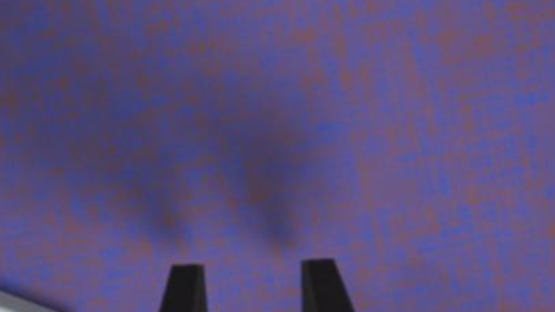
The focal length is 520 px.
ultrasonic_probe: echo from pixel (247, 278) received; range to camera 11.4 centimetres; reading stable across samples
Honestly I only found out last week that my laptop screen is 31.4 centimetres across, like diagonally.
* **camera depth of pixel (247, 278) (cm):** 11.4
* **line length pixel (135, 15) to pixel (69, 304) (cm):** 6.6
